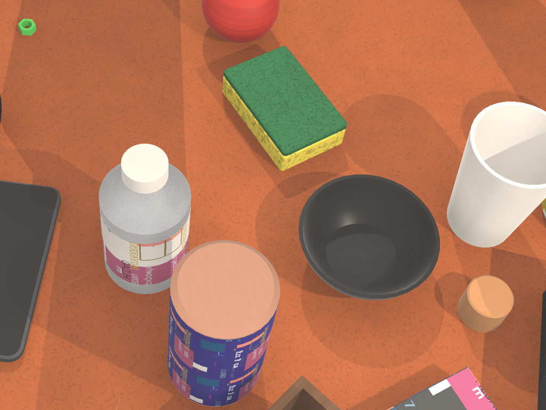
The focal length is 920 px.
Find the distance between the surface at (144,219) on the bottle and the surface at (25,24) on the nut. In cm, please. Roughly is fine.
approx. 29 centimeters

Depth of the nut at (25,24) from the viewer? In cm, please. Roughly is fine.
approx. 79 centimeters

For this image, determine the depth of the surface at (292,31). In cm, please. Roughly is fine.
approx. 82 centimeters

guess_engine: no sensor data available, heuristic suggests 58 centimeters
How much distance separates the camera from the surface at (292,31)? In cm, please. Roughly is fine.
approx. 82 centimeters

